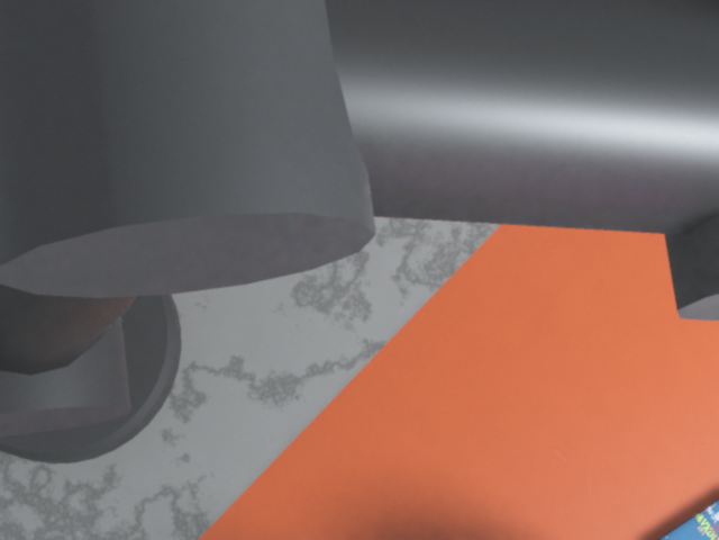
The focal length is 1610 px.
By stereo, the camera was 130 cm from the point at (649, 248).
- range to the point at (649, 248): 130 cm
